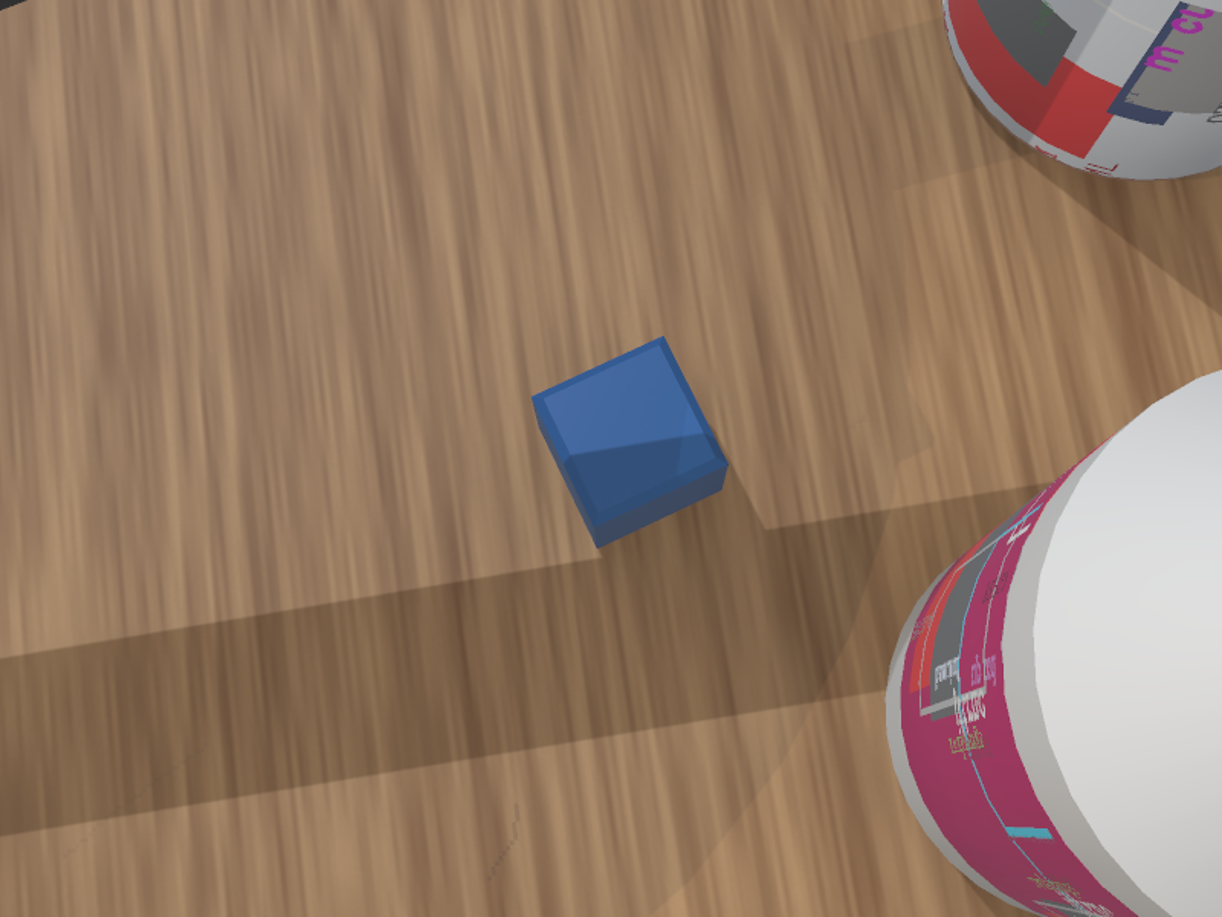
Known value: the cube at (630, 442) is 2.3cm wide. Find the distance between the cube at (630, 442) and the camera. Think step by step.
Physical size: about 2.3 cm (your figure)
Edge pixels: (561, 474), (699, 408)
Size in pixels = sqrt((699 - 561)^2 + (474 - 408)^2) = 153 px
Focal length: about 1570 px
Distance = focal length * physical size / size in pixels = 1570 * 2.3 / 153 = 23.6 cm
